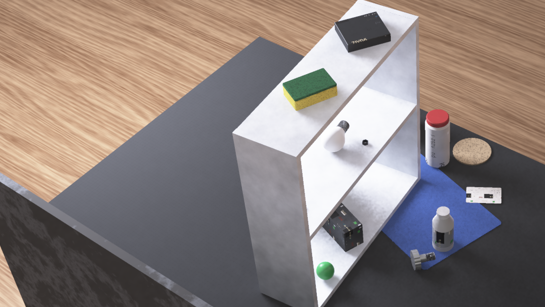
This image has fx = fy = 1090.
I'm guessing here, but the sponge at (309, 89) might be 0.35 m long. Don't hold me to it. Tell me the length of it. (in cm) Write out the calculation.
Distance from the camera ≈ 222.0 cm
Edges: (286, 98), (333, 80)
Apparent size = √((333 - 286)² + (98 - 80)²) = 50 px
Physical size = distance from the camera · apparent size / focal length = 222.0 · 50 / 1090 = 10.2 cm
